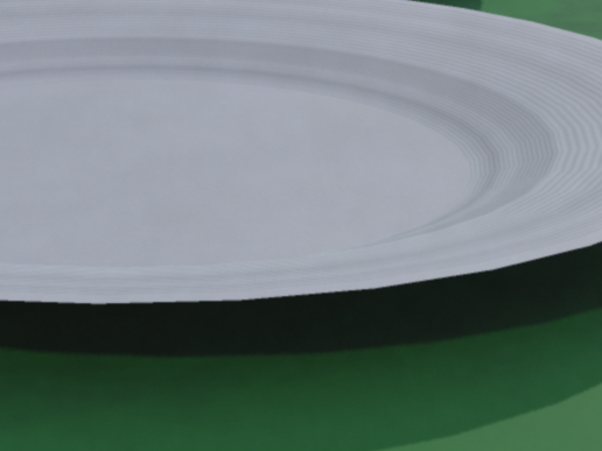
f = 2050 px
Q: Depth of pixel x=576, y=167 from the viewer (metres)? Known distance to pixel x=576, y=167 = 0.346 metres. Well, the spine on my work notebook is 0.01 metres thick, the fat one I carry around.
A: 0.346
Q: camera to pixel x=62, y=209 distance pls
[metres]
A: 0.341
